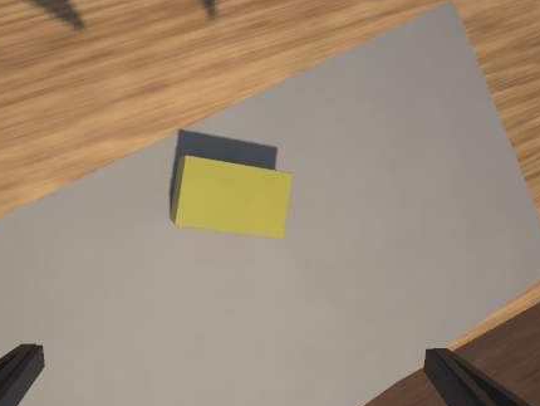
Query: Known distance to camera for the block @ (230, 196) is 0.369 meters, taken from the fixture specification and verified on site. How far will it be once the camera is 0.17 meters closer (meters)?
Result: 0.199 meters.
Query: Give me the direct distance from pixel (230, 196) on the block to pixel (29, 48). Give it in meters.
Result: 0.234 meters.
